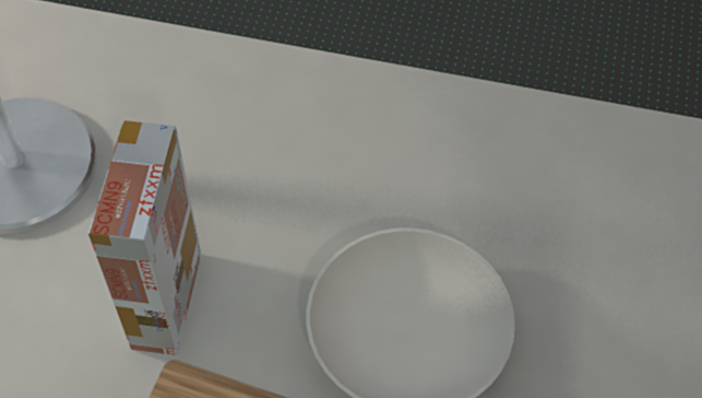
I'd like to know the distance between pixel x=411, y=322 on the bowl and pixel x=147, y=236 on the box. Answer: 247 mm
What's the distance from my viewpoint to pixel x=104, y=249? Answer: 670 mm
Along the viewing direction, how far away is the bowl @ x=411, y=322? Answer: 816 mm
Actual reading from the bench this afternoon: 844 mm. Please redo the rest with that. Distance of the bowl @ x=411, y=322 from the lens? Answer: 844 mm
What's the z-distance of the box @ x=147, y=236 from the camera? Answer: 684 mm
